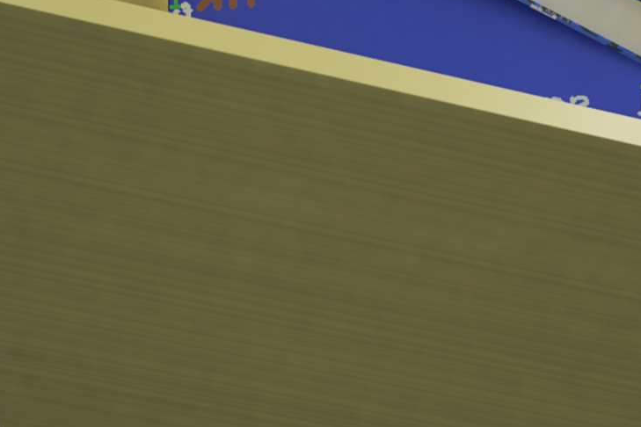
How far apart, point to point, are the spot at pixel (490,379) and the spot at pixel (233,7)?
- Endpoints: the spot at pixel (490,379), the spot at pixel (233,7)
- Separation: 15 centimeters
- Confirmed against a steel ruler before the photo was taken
15 centimeters

